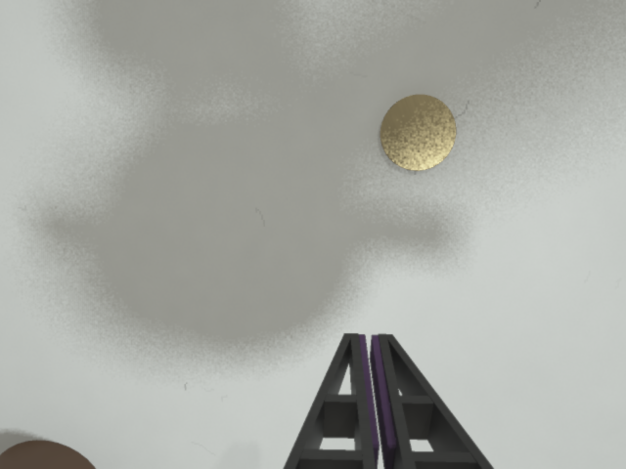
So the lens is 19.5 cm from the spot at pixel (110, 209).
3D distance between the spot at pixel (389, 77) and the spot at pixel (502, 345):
11.8 cm
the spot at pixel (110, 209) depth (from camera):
19.5 cm
